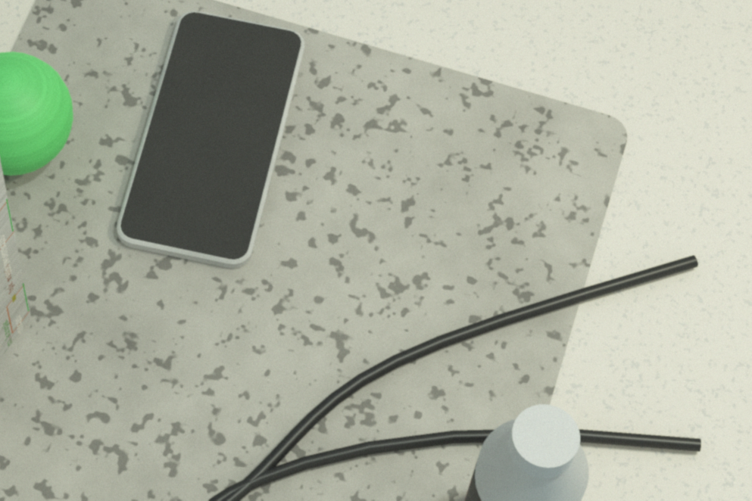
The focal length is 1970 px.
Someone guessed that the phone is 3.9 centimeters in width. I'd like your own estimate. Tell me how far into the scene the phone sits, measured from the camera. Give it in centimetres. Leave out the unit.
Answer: 108.4
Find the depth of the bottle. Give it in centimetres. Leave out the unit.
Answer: 86.4
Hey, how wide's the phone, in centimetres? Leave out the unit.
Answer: 7.5
